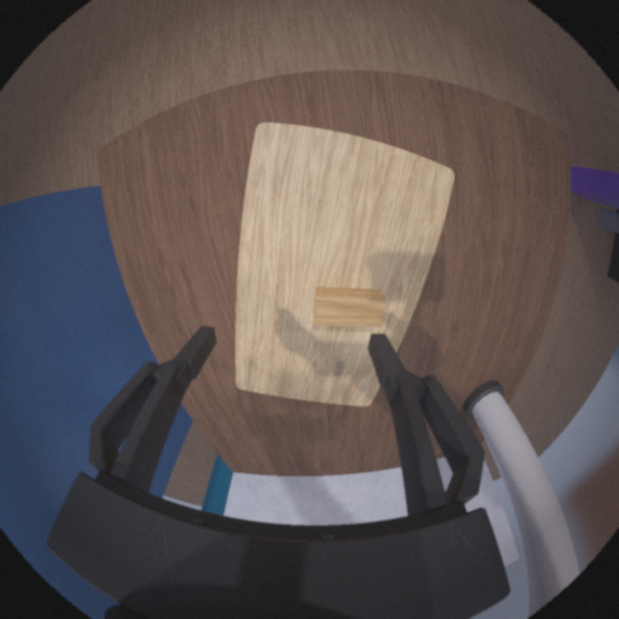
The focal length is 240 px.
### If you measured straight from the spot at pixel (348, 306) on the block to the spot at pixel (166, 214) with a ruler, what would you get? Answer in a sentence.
The spot at pixel (348, 306) on the block and the spot at pixel (166, 214) are 23.4 centimeters apart.

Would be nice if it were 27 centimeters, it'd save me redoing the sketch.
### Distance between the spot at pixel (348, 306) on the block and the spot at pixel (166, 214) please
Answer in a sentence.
The spot at pixel (348, 306) on the block and the spot at pixel (166, 214) are 23.4 centimeters apart.

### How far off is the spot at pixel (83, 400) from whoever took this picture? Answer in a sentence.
The distance between the lens and the spot at pixel (83, 400) is 28.9 centimeters.

